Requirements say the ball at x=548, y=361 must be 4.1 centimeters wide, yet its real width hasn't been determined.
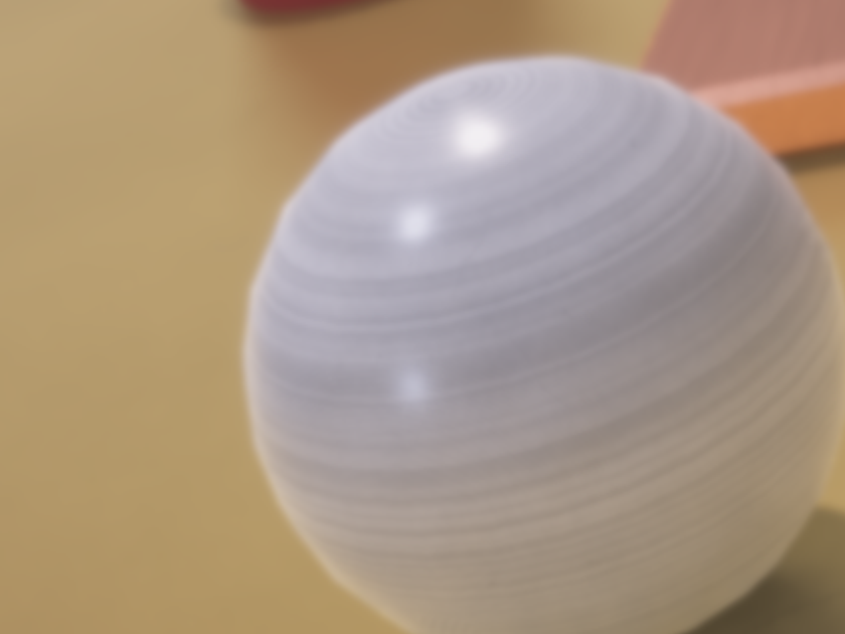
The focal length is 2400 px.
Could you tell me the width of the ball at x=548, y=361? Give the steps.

Depth ≈ 21.5 cm
Opposite edges: (288, 517), (805, 206)
Size in pixels = √((805 - 288)² + (517 - 206)²) = 603 px
Physical size = depth · size in pixels / focal length = 21.5 · 603 / 2400 = 5.4 cm
